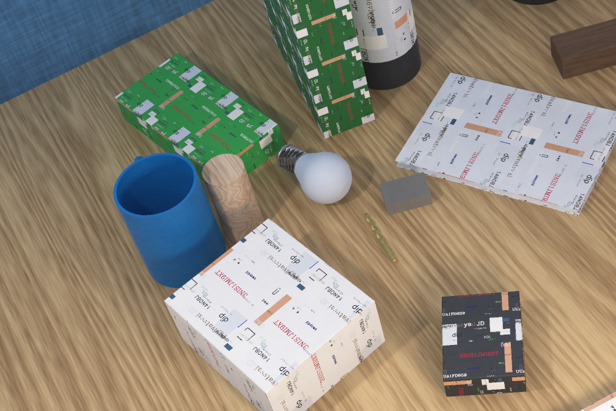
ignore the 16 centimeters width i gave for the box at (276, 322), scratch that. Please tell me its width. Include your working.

Depth ~ 109.7 cm
Edge pixels: (217, 370), (333, 269)
Size in the image = sqrt((333 - 217)**2 + (370 - 269)**2) = 154 px
Focal length ~ 1230 px
True size = depth * size in the image / focal length = 109.7 * 154 / 1230 = 13.7 cm
